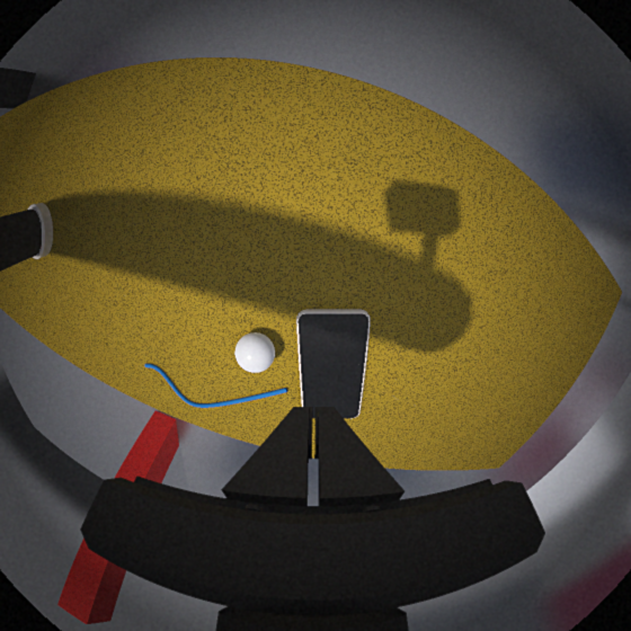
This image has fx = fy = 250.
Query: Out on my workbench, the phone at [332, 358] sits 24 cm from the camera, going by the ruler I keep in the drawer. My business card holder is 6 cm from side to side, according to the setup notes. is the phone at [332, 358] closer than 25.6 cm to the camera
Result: Yes.
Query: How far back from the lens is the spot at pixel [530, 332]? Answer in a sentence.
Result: The spot at pixel [530, 332] sits 23 cm from the camera.
